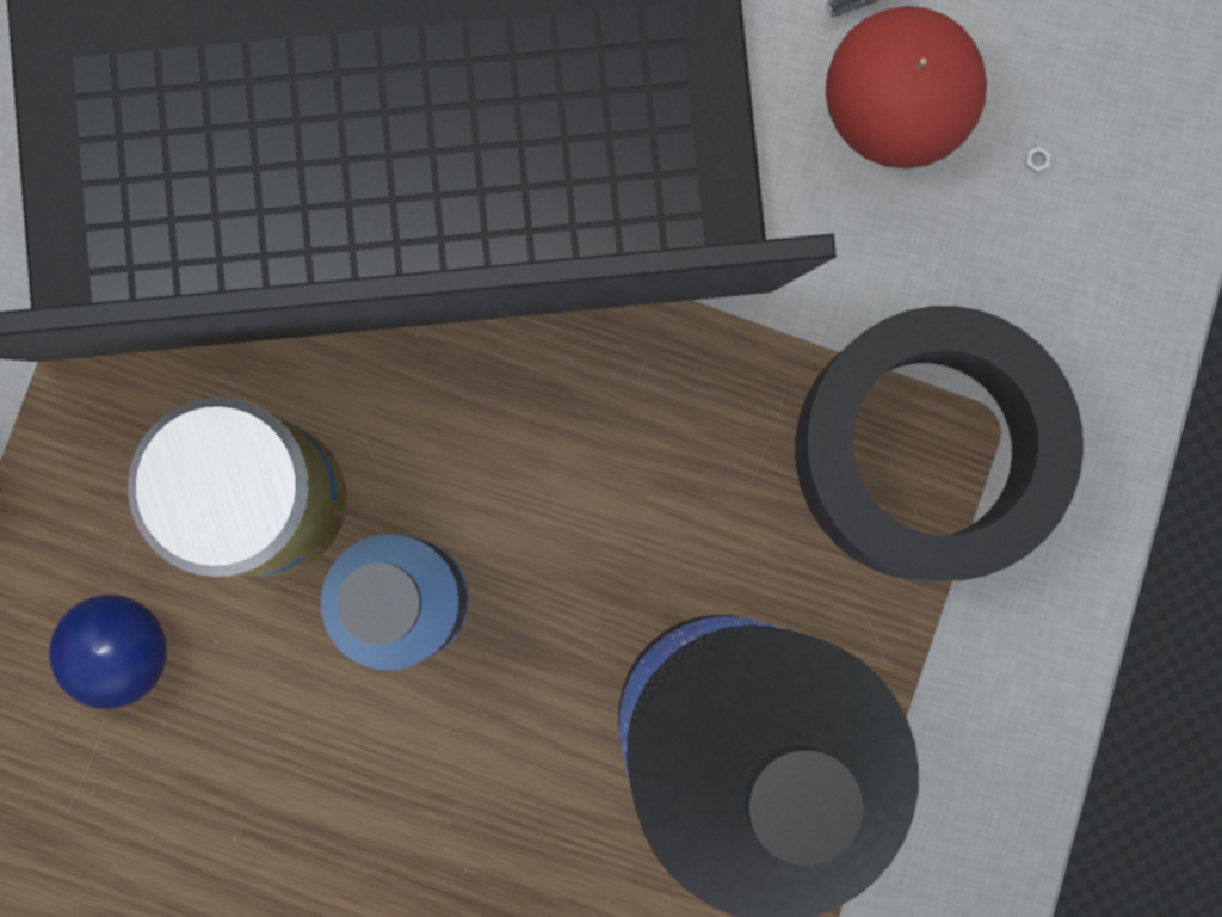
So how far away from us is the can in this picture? ~68 cm
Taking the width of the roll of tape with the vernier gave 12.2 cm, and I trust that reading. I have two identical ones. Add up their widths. 24.4 cm
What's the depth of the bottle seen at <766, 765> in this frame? ~51 cm
